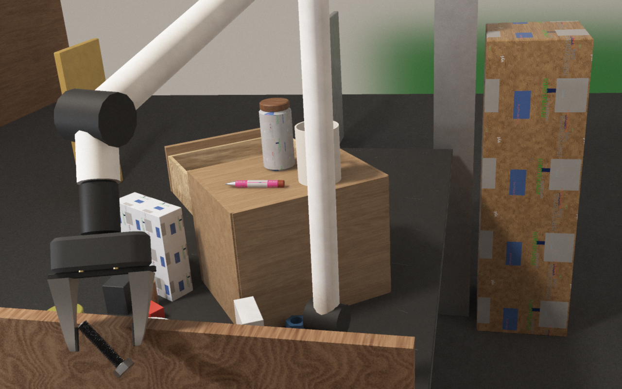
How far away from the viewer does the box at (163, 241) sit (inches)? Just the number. 57.6
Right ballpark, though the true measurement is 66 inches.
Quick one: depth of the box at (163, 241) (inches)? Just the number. 66
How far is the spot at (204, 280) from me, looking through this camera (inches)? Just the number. 71.2
